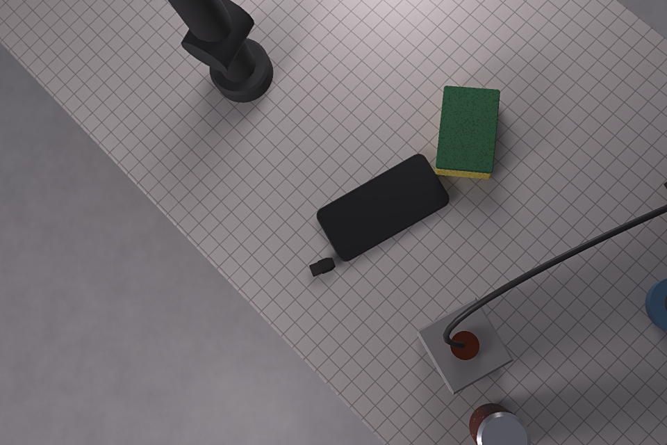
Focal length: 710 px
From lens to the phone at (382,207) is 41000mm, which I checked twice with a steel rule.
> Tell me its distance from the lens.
It looks closer to 893mm, so I'd double-check that 41000mm.
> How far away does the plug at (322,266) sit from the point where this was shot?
about 887mm
